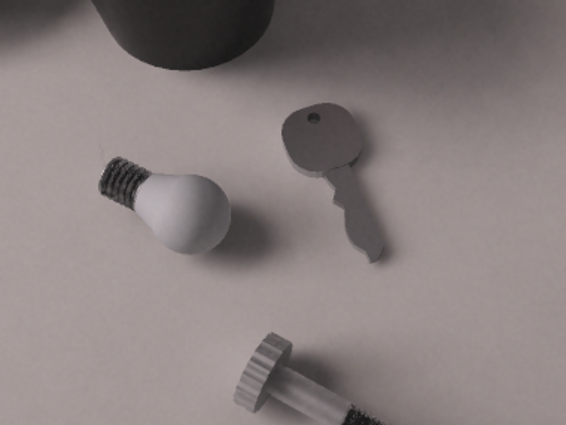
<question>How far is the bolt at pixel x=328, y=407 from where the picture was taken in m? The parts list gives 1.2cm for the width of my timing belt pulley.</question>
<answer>0.173 m.</answer>
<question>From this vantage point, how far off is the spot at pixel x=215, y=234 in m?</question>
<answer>0.193 m.</answer>
